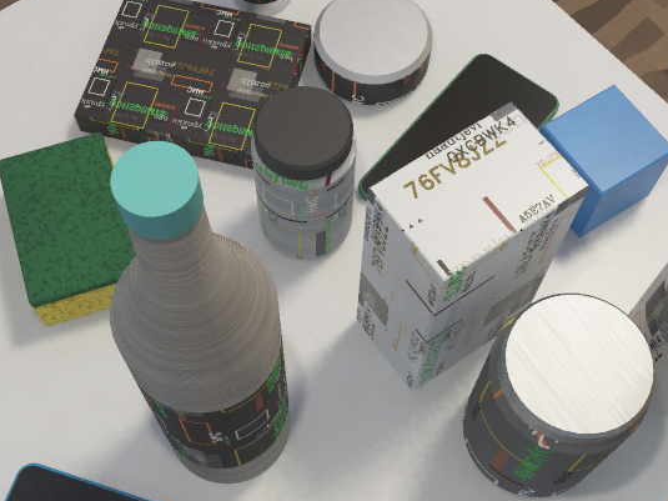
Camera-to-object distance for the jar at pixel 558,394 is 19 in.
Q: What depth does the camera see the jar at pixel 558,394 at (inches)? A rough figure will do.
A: It's 19 in away.
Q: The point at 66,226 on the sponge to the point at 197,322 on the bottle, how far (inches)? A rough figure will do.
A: It comes to 10 in.
